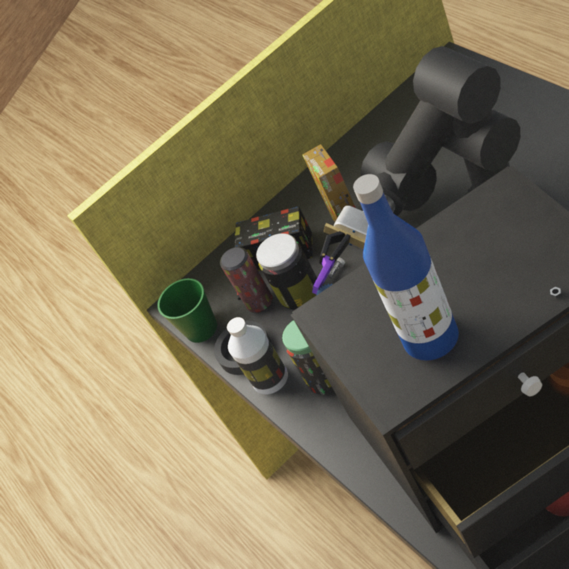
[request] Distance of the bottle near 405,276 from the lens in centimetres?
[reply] 124 centimetres
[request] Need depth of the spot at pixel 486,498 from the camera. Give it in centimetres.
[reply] 141 centimetres
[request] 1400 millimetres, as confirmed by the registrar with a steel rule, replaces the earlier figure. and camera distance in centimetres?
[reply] 140 centimetres
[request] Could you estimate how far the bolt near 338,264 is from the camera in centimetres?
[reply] 189 centimetres
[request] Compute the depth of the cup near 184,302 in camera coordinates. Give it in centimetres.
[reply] 191 centimetres
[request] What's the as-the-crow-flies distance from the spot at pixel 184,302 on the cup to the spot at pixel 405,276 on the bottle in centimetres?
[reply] 76 centimetres
